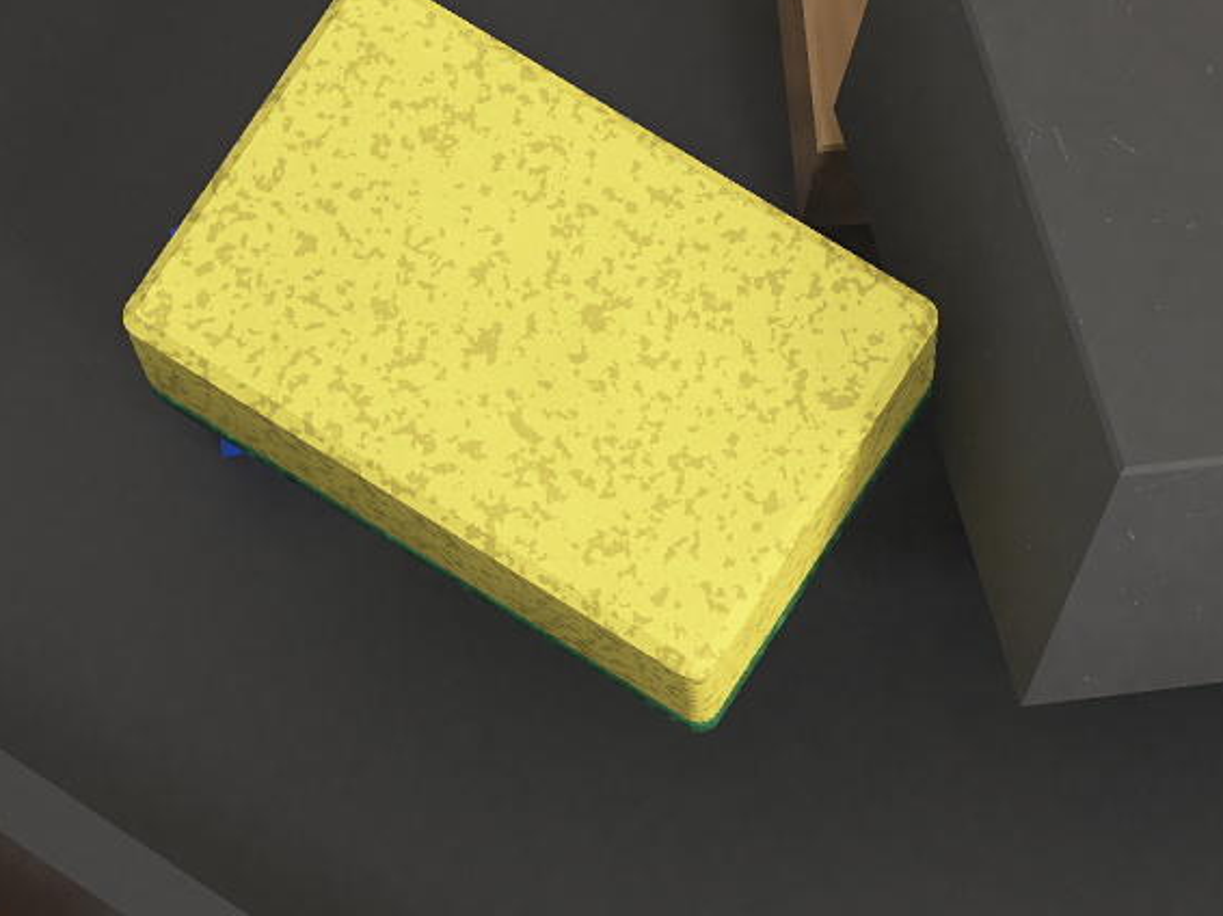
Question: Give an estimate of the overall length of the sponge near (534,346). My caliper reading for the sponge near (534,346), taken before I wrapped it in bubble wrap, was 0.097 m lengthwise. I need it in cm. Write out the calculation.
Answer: Real size = 9.7 cm (given)
Answer: 9.7 cm
